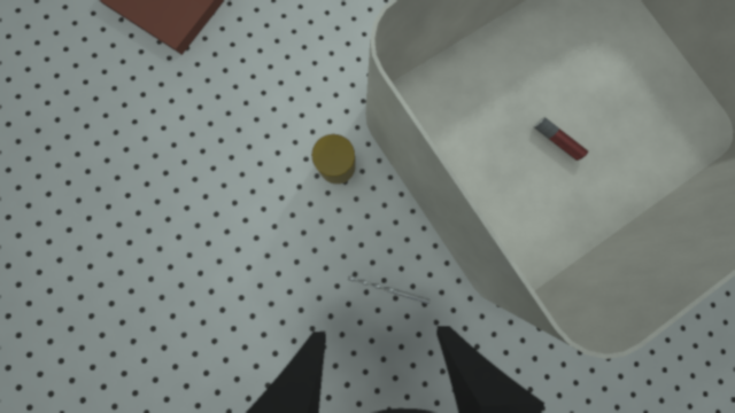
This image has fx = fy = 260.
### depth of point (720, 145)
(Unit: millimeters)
approx. 220 mm

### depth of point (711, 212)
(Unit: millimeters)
approx. 168 mm

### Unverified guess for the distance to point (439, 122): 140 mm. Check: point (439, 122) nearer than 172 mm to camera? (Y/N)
N

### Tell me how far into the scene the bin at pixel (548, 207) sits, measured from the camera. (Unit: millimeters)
approx. 210 mm

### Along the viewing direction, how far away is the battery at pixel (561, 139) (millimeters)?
approx. 205 mm

